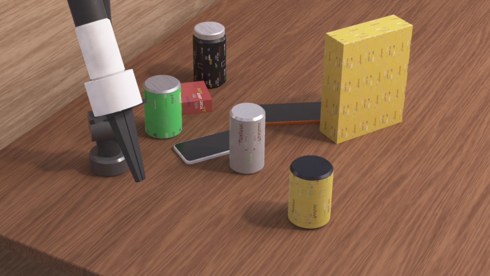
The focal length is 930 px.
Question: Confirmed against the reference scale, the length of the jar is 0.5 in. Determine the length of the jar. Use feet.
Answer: I think there's been a mix-up: it looks like 0.5ft, not 0.5 in.

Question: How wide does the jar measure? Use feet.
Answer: Approx. 0.2ft.

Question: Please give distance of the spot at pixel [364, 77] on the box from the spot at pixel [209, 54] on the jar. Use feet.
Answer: Approx. 1.2ft.

